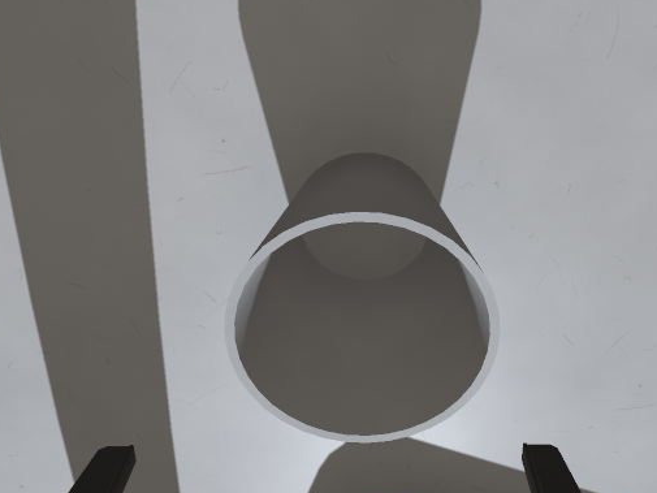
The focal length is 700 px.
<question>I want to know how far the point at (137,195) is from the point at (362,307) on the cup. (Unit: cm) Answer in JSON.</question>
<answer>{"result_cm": 10}</answer>
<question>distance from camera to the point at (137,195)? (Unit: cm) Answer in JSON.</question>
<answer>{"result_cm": 28.5}</answer>
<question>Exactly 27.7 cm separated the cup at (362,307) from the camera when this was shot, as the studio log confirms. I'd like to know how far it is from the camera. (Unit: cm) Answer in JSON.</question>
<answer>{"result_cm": 27.7}</answer>
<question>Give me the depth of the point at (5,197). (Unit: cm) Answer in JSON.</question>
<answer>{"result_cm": 28.8}</answer>
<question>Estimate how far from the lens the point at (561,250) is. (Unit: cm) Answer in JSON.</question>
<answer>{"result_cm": 28.4}</answer>
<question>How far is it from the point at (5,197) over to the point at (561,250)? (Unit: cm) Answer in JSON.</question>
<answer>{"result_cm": 22.6}</answer>
